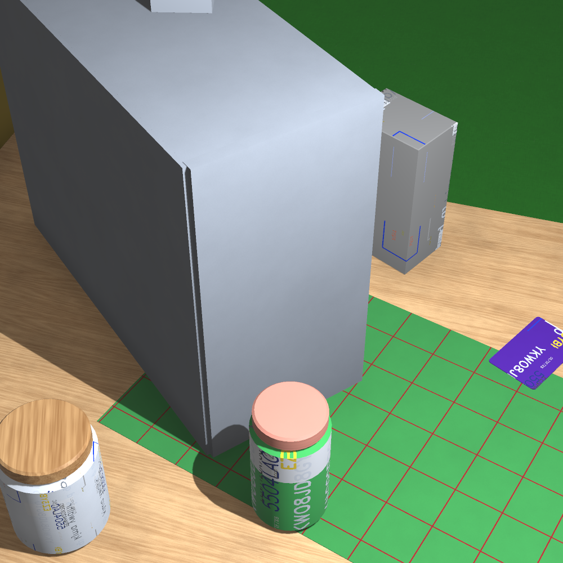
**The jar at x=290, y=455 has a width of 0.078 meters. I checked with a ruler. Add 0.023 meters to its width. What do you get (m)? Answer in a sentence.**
It works out to 0.101 meters.

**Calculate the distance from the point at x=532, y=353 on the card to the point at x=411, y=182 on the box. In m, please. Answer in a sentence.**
A string stretched from the point at x=532, y=353 on the card to the point at x=411, y=182 on the box would measure 0.253 meters.

